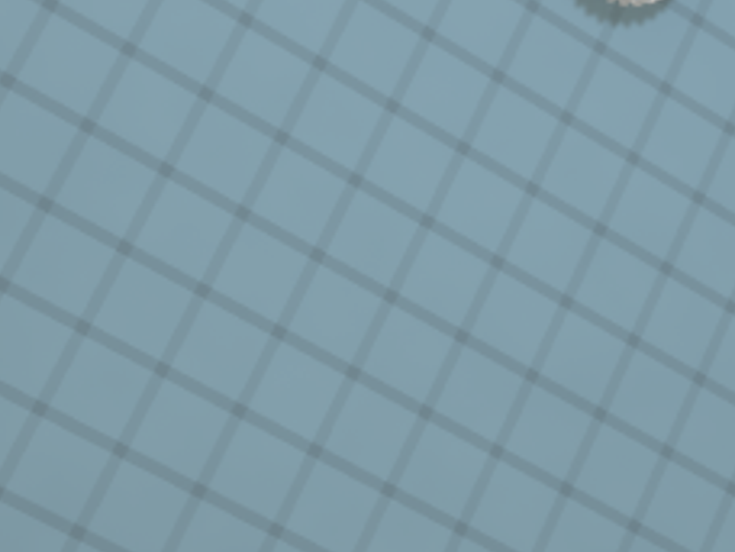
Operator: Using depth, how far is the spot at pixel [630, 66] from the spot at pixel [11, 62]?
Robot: around 0.218 metres
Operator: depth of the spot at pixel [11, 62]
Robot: around 0.398 metres
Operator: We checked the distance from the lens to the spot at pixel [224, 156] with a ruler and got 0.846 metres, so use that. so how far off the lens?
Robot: 0.846 metres
